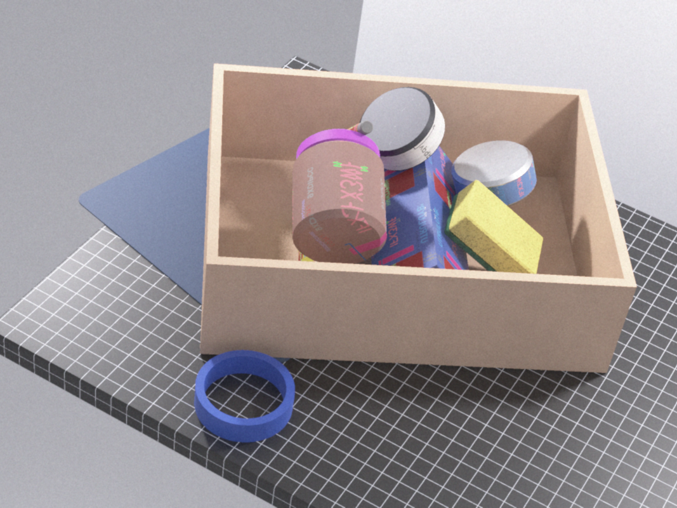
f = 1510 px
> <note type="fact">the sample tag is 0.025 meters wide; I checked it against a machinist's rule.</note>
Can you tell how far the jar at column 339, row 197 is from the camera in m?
1.4 meters
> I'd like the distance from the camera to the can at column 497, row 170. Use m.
1.54 meters
